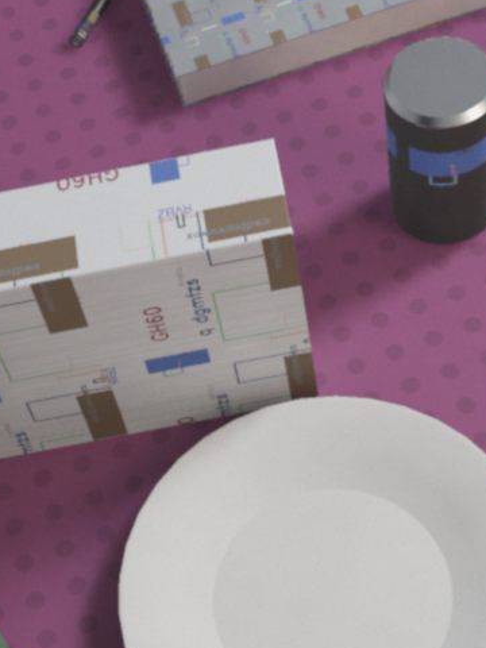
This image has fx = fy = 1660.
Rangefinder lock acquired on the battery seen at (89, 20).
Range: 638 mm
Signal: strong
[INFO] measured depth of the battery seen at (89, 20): 638 mm
